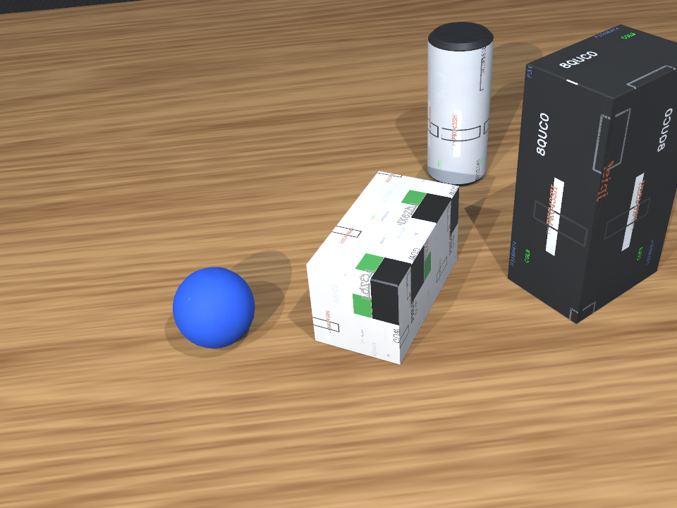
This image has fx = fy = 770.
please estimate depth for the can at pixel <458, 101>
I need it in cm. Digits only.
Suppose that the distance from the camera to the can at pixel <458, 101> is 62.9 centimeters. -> 62.9
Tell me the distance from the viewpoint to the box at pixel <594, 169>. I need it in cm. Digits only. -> 46.3
